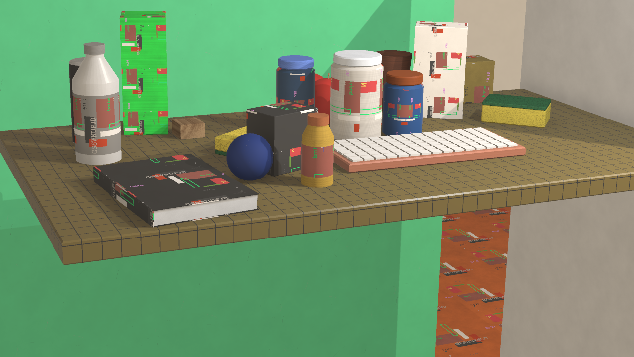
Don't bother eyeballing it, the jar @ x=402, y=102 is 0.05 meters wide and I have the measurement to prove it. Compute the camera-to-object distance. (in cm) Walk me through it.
True span = 5.0 cm (given)
Opposite edges: (383, 102), (422, 103)
Span in pixels = sqrt((422 - 383)**2 + (103 - 102)**2) = 39 px
Focal length ~ 1070 px
Distance = focal length * true span / span in pixels = 1070 * 5.0 / 39 = 137.2 cm
